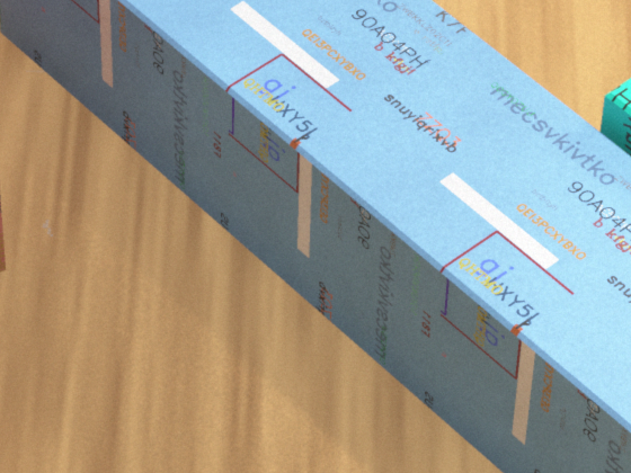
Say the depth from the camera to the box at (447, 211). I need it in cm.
About 57.3 cm.
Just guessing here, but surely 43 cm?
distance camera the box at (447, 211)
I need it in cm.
Maybe 57.3 cm.
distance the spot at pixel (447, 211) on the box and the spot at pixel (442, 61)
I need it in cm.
They're about 3.7 cm apart.
